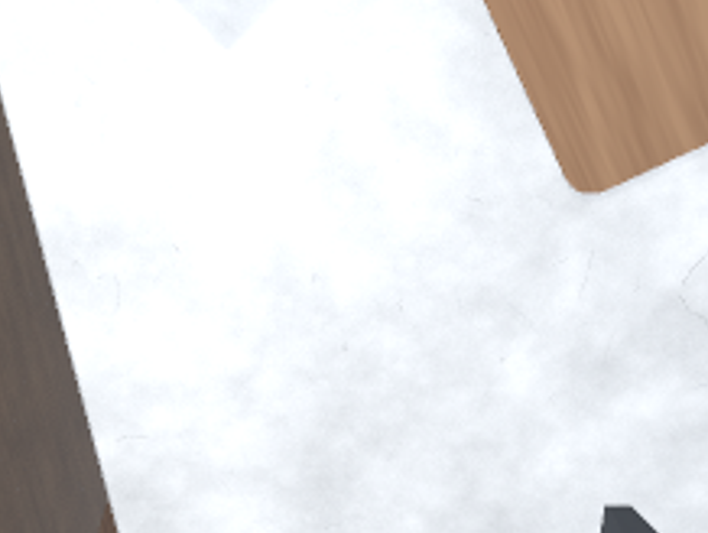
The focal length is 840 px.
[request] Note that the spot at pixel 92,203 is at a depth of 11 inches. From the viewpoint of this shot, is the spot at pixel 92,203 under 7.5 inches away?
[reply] No
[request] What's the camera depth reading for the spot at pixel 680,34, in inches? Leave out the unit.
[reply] 10.5
